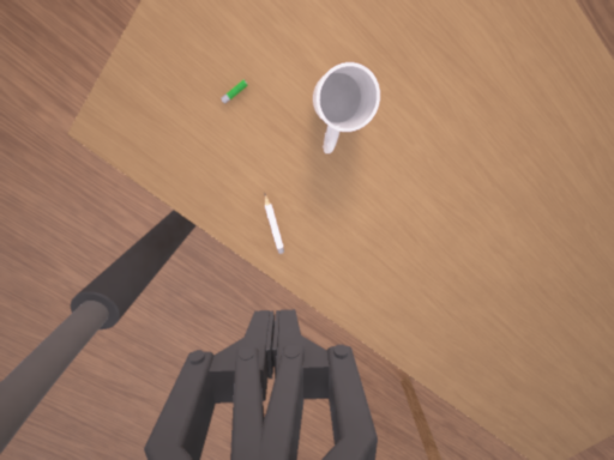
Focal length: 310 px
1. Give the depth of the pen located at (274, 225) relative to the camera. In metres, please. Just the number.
0.529
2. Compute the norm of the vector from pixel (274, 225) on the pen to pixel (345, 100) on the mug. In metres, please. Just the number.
0.232
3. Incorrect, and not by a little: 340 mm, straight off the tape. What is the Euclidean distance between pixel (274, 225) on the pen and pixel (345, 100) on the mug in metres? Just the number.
0.34
